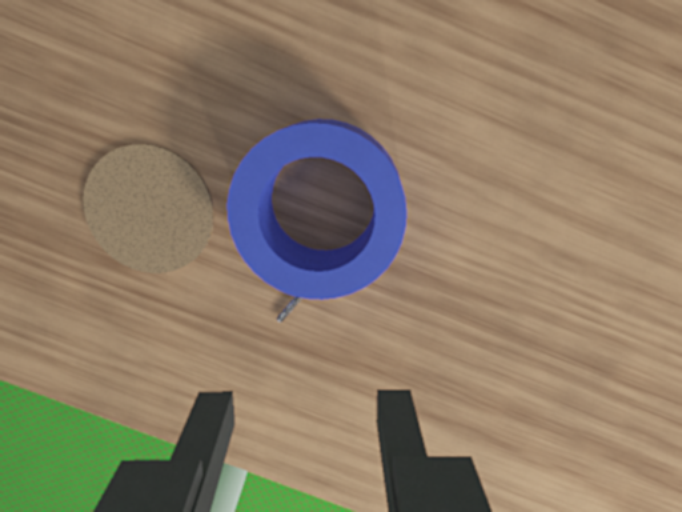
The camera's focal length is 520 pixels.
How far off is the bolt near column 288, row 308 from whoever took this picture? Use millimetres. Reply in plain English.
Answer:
Roughly 397 mm from the viewpoint.
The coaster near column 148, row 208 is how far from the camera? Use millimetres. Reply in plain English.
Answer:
Maybe 382 mm.
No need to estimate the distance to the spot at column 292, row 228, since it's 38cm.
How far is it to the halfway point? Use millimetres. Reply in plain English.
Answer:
Going by the figure you gave, it's 190 mm.
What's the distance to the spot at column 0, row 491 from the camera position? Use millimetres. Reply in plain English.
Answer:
1279 mm from the camera.
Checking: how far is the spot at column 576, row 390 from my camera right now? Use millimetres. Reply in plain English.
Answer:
It's 407 mm away.
